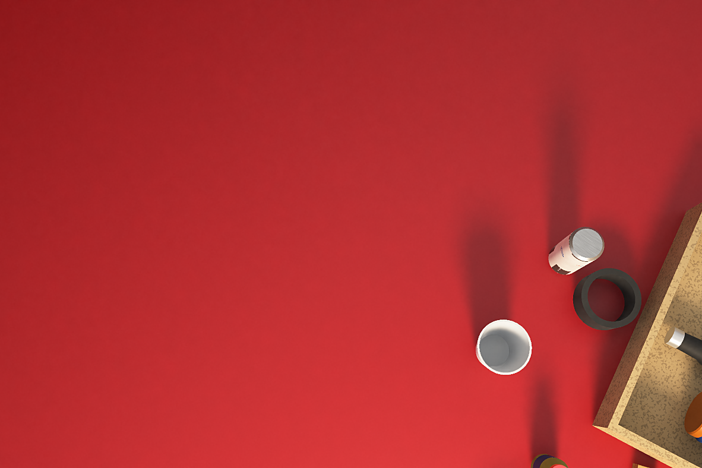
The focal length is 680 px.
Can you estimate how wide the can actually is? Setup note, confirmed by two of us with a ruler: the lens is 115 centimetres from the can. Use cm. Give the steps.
Depth = 115.0 cm (from the question)
Edge pixels: (567, 236), (584, 265)
Size in the image = √((584 - 567)² + (265 - 236)²) = 34 px
Physical size = depth × size in the image / focal length = 115.0 × 34 / 680 = 5.8 cm
